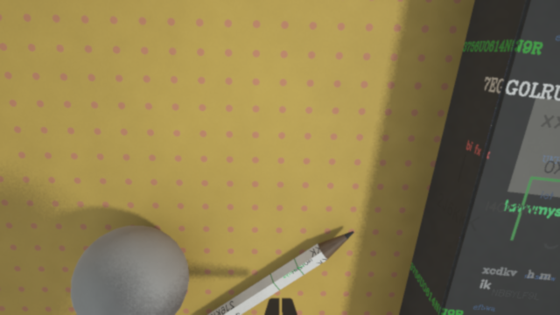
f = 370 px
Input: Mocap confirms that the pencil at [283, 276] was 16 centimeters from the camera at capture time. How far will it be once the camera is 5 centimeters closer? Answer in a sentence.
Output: Going by the figure you gave, it's 11 centimeters.
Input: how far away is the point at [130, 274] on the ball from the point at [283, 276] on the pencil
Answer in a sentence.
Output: Taking depth into account, the point at [283, 276] on the pencil and the point at [130, 274] on the ball are 6.3 centimeters apart.
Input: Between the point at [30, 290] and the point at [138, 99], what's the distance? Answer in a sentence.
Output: The point at [30, 290] and the point at [138, 99] are 10.5 centimeters apart.
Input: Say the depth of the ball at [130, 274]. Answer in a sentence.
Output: Along the camera's viewing axis, the ball at [130, 274] is 12.6 centimeters out.
